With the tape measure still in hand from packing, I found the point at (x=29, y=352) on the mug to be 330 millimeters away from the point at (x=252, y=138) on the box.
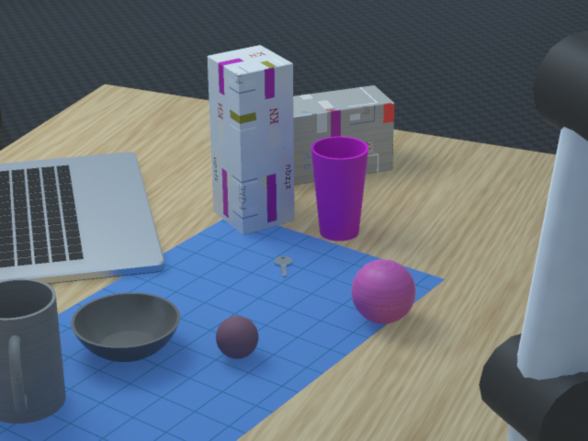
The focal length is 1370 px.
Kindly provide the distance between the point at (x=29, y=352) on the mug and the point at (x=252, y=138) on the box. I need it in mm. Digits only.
330
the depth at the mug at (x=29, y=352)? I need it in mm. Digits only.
949
